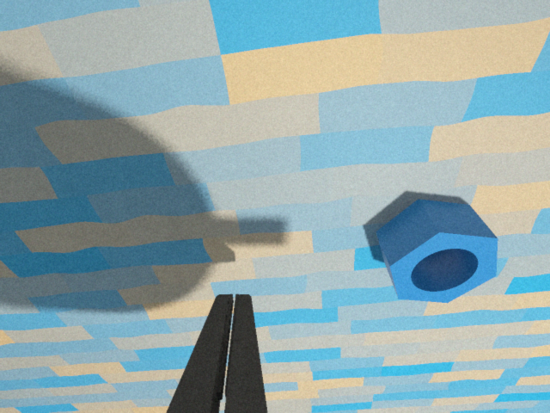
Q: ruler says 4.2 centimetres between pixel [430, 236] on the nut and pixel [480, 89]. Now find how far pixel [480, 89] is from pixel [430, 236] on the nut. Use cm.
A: 4.2 centimetres
